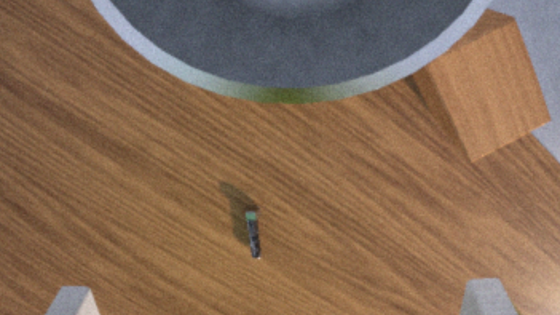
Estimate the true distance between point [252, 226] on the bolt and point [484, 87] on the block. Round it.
0.12 m
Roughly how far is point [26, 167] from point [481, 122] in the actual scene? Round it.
0.21 m
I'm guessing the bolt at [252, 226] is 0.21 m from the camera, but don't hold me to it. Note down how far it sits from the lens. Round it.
0.22 m
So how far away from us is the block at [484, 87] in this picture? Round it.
0.14 m
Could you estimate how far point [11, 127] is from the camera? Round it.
0.21 m
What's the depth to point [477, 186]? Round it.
0.21 m
